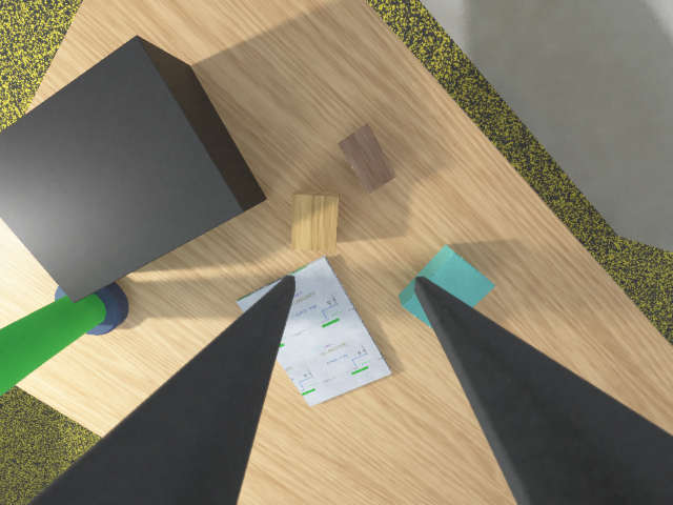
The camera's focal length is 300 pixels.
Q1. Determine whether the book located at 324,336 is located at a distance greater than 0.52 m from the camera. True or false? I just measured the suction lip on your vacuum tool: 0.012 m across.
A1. False.

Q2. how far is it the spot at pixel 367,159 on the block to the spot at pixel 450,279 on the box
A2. 0.17 m.

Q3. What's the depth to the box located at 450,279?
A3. 0.36 m.

